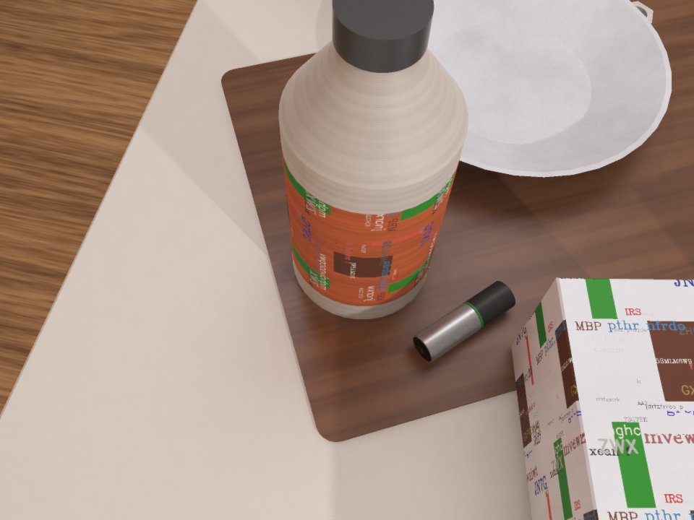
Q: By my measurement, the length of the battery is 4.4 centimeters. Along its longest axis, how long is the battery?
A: 4.4 centimeters
